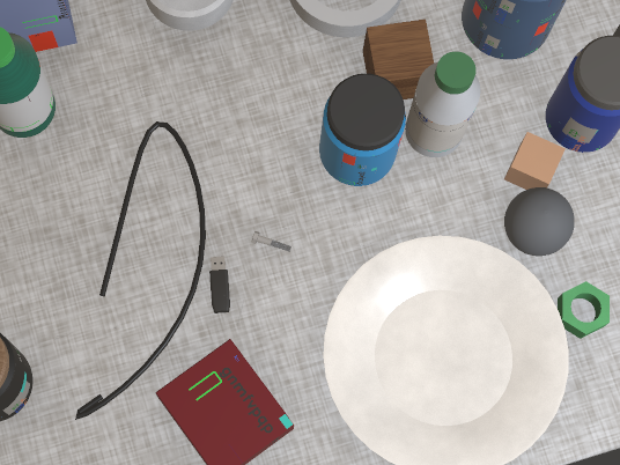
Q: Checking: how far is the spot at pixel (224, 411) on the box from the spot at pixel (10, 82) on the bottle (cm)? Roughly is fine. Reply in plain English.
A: 31 cm
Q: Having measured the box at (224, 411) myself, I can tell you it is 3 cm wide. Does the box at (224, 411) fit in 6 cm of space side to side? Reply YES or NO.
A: YES.
